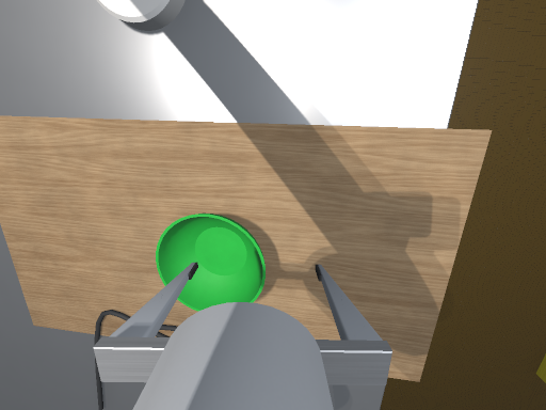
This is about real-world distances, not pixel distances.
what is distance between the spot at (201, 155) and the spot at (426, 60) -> 23.1 cm
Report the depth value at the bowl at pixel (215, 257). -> 29.1 cm
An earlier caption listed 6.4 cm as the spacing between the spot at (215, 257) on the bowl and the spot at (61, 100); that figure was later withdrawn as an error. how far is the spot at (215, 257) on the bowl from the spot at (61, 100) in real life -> 24.6 cm
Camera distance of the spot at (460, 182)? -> 23.3 cm
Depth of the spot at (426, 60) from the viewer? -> 21 cm
